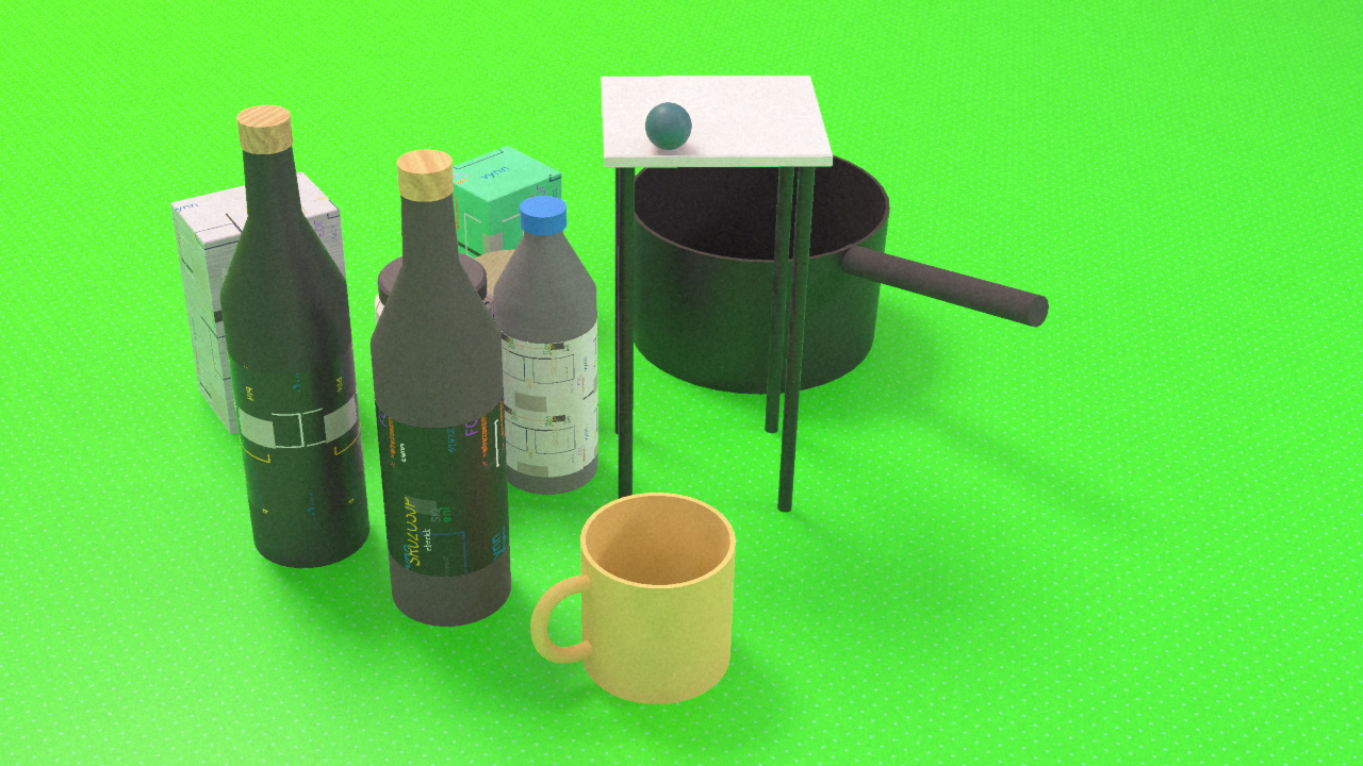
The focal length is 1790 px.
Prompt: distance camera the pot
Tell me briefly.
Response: Roughly 129.2 cm from the viewpoint.

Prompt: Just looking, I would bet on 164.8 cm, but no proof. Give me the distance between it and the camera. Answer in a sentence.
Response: The depth is 129.2 cm.

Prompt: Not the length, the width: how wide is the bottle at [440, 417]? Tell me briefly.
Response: 7.4 cm or so.

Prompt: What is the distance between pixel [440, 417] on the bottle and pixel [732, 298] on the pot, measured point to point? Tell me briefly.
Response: roughly 33 cm

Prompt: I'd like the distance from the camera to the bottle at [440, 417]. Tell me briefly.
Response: About 102.4 cm.

